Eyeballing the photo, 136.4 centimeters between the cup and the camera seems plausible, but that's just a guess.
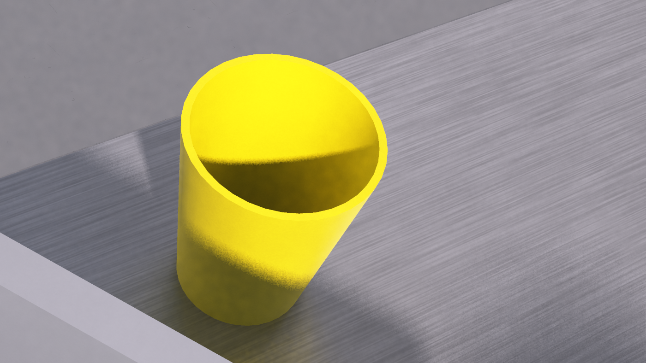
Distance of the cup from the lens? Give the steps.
Actual size ≈ 7.0 cm
Edge pixels: (179, 187), (371, 193)
Apparent size = √((371 - 179)² + (193 - 187)²) = 192 px
Focal length ≈ 1340 px
Depth = focal length · actual size / apparent size = 1340 · 7.0 / 192 = 48.9 cm
